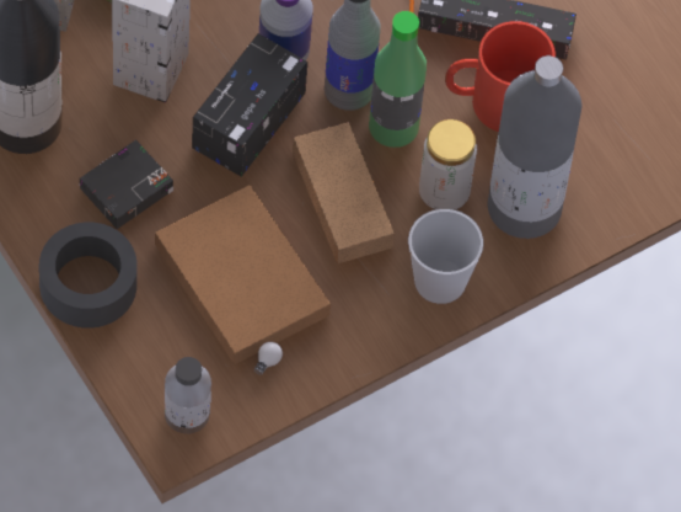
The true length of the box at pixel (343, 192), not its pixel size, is 0.16 m.
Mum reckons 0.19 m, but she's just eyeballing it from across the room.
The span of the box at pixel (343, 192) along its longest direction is 0.16 m.
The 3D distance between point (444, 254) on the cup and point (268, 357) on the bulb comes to 0.25 m.
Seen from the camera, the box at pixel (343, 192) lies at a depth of 4.74 m.
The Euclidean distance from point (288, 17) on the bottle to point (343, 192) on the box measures 0.22 m.
